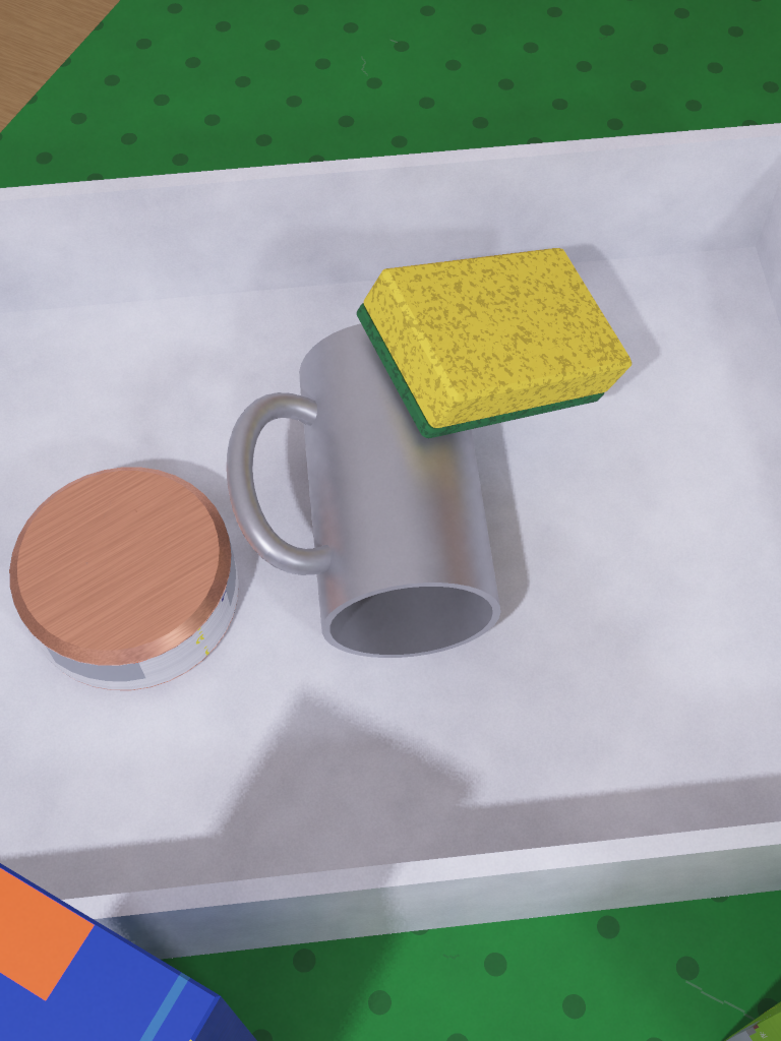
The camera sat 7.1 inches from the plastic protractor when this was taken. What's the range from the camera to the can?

19.2 inches

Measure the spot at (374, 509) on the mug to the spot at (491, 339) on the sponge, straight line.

3.1 inches

